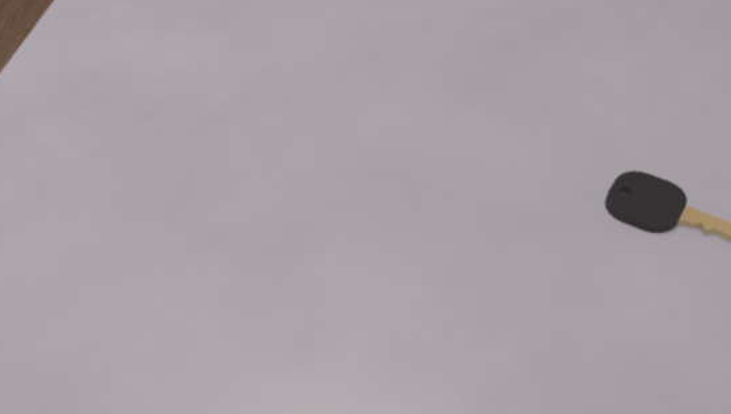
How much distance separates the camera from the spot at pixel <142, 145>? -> Approximately 29 centimeters
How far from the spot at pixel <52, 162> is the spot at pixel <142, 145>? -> Approximately 3.9 centimeters
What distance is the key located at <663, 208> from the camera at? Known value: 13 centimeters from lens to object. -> 13 centimeters
